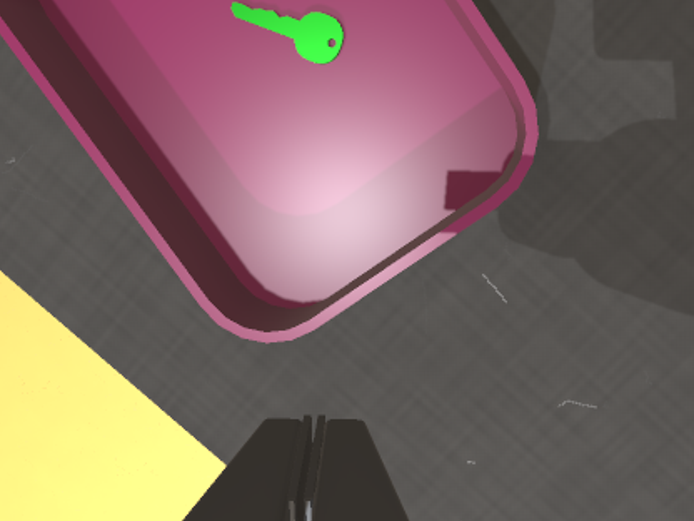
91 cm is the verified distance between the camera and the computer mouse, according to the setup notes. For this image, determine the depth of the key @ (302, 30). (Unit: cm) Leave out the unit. 31.3
